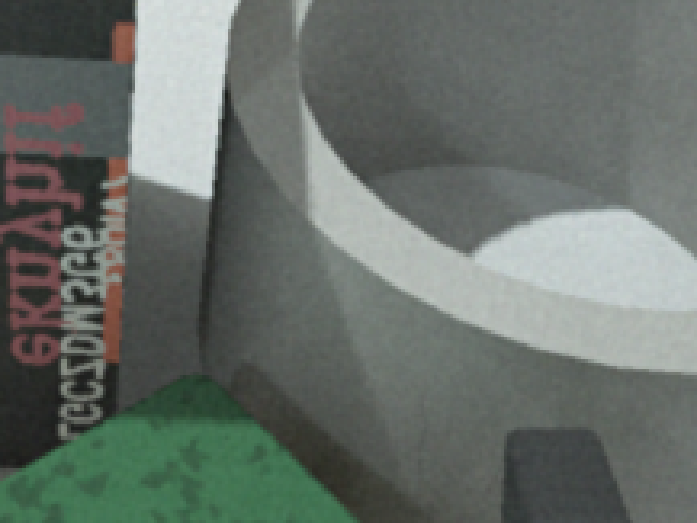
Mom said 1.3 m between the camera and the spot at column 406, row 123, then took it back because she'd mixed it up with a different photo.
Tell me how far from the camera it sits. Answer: 0.226 m, roughly.
